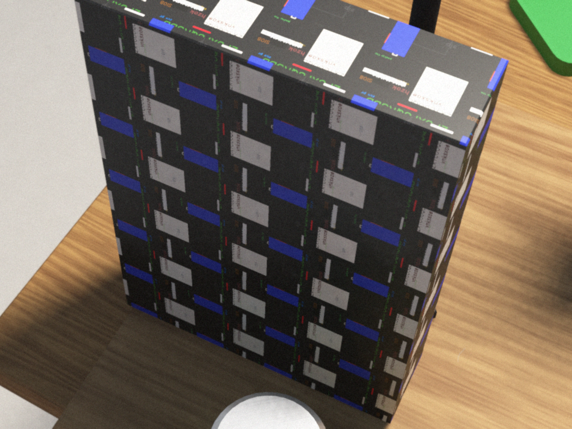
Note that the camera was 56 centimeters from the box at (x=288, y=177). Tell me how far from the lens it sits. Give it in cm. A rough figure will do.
56 centimeters
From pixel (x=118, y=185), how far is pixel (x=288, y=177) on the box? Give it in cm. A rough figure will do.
13 centimeters
